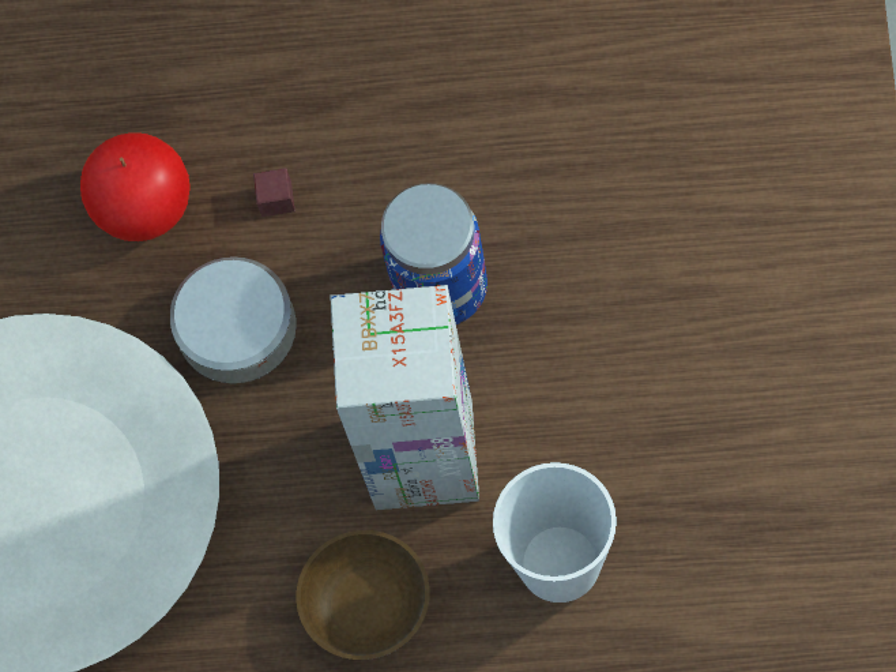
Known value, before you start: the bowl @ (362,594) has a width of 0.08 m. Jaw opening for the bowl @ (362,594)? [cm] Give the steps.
Real span = 8.0 cm, as given
No estimate is needed, so the answer is 8.0 cm.
